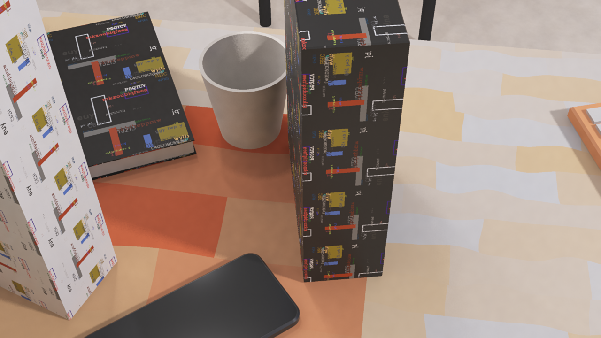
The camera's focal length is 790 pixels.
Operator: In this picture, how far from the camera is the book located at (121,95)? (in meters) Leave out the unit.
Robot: 0.694
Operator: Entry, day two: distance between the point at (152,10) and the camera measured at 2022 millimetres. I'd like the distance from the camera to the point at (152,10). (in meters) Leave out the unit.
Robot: 2.022
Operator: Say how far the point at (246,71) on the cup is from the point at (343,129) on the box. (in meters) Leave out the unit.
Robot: 0.246
